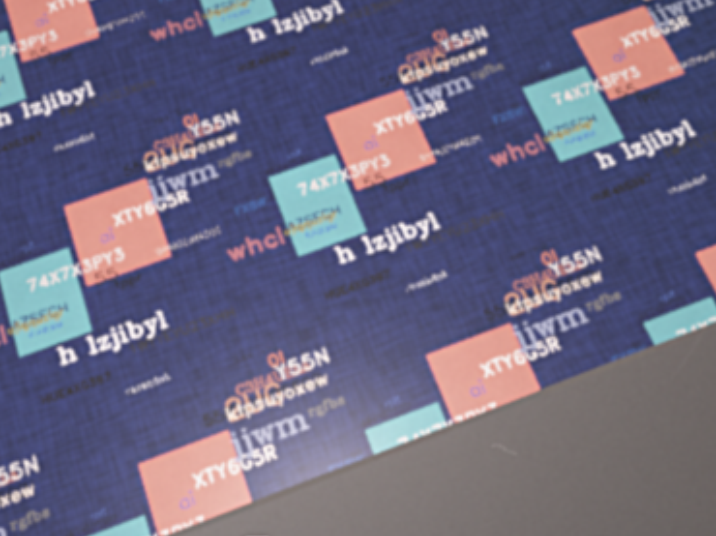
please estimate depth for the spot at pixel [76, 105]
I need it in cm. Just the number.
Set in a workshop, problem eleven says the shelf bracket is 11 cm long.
119.1
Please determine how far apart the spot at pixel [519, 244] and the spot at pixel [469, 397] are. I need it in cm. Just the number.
17.8
